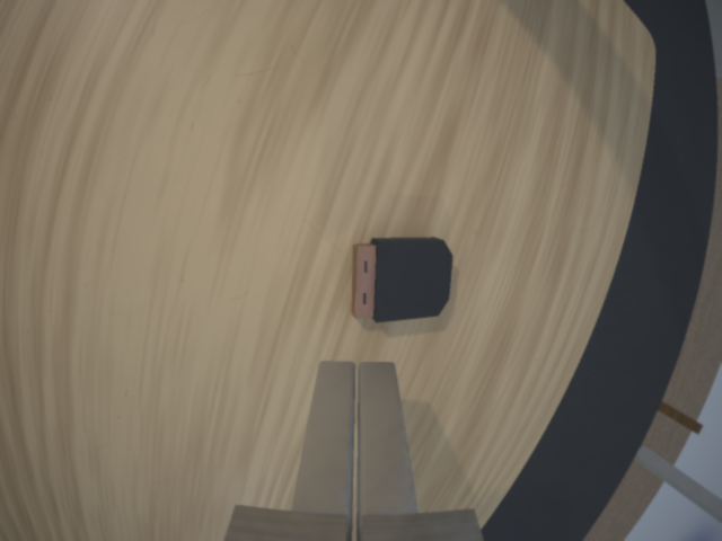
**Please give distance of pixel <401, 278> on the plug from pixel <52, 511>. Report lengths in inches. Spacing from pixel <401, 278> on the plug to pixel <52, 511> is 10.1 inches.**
10.1 inches

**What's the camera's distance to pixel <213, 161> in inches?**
~5 inches

